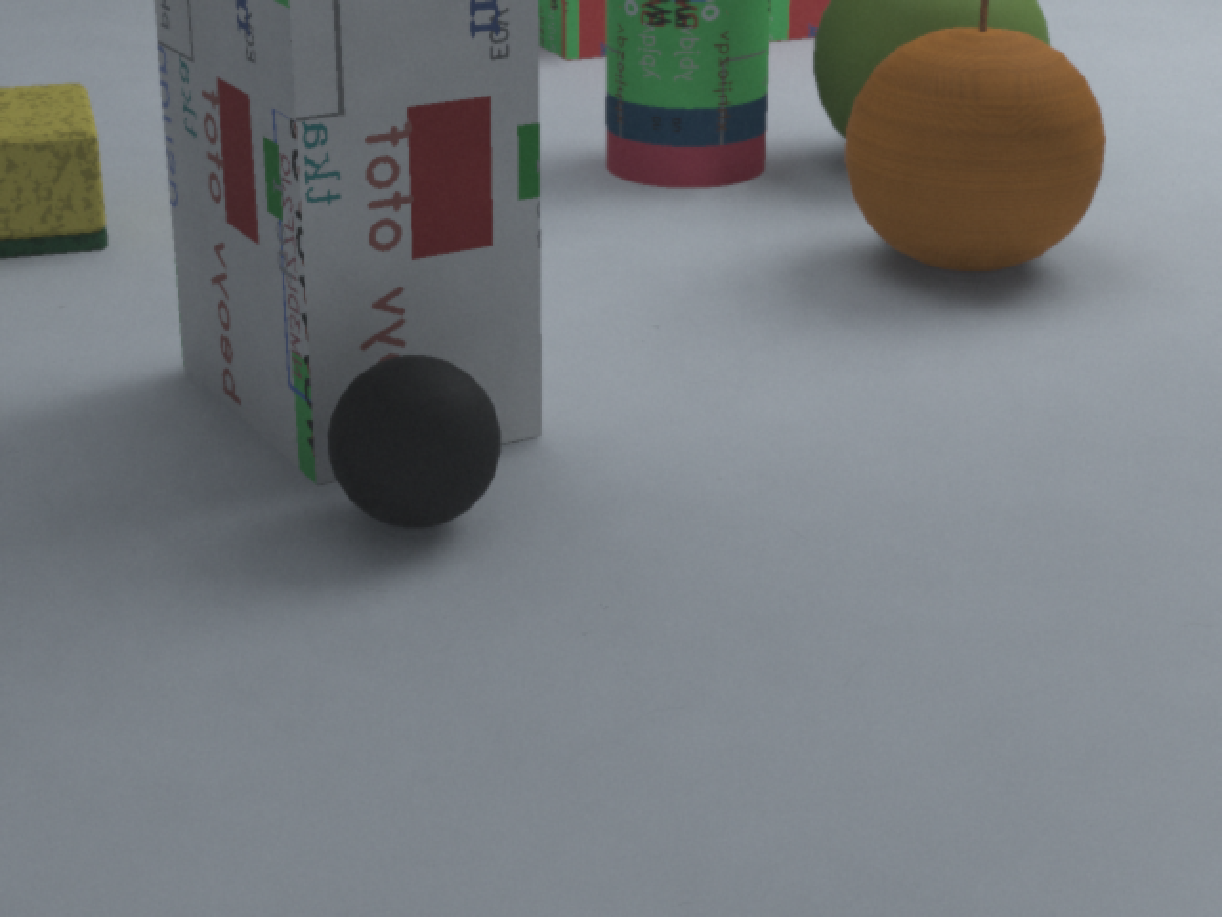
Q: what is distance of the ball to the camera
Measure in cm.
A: about 47.2cm
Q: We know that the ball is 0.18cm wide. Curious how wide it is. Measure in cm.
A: 0.18cm can't be right. It looks like about 3.9cm.
